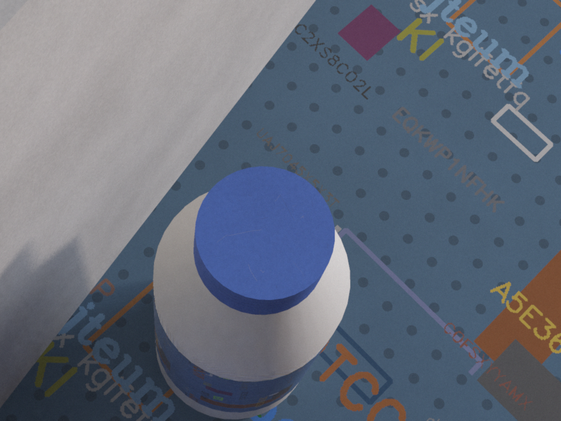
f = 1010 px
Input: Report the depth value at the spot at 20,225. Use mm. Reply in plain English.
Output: Roughly 222 mm from the viewpoint.
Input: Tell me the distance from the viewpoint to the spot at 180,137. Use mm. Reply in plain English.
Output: Looks like 305 mm.
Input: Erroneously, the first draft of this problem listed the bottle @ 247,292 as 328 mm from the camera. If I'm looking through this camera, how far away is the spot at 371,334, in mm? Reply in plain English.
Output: Roughly 324 mm from the viewpoint.
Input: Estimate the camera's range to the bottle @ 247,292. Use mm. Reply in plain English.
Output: Approximately 211 mm.
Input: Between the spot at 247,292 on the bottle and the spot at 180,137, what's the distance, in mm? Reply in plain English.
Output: Roughly 104 mm.
